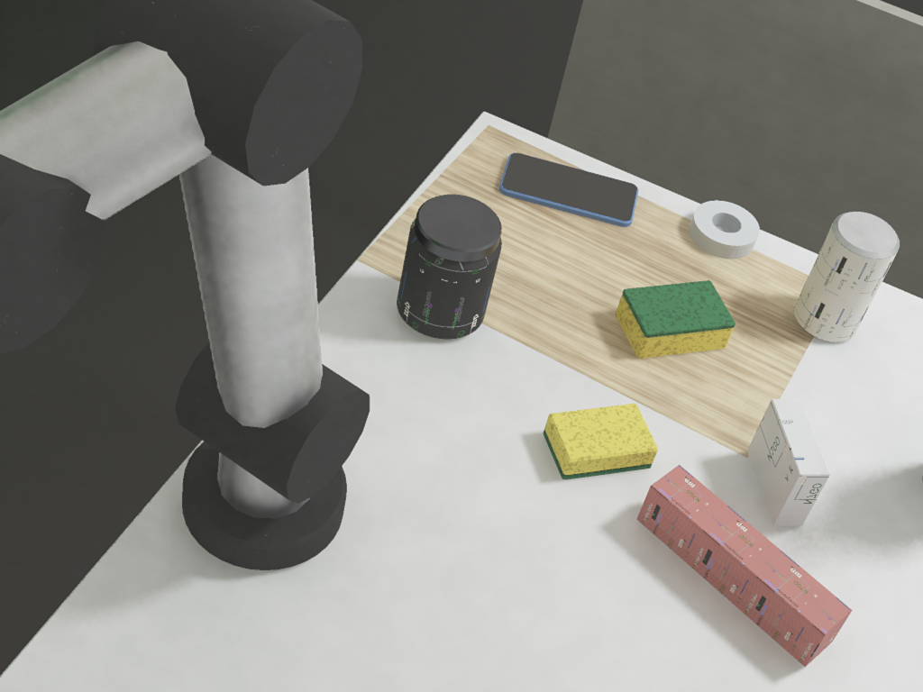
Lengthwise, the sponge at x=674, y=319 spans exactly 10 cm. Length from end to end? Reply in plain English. Along its longest axis, the sponge at x=674, y=319 measures 10 cm.
